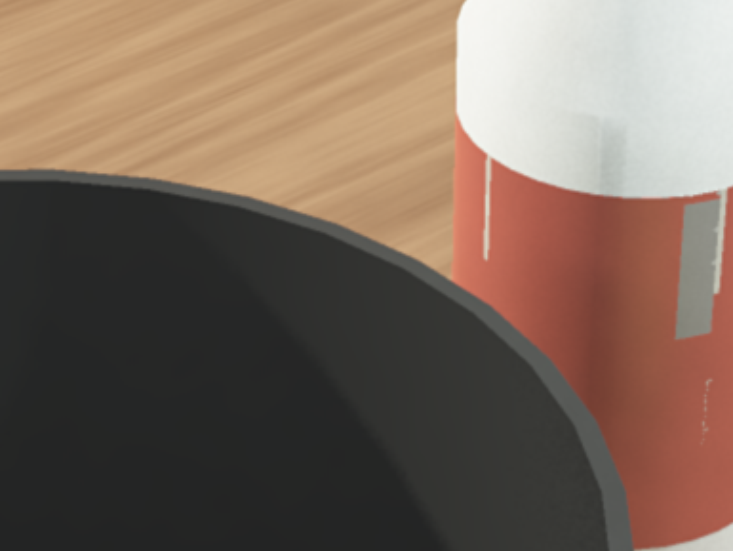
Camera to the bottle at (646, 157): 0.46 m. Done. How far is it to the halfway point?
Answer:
0.23 m
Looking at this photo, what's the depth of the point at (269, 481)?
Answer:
roughly 0.457 m
